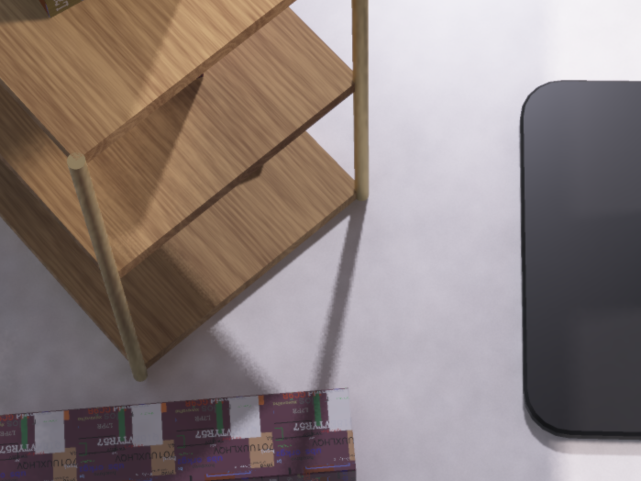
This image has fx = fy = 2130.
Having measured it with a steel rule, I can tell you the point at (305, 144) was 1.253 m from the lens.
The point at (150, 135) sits 1.103 m from the camera.
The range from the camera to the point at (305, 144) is 1.253 m.
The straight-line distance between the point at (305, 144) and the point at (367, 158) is 0.066 m.
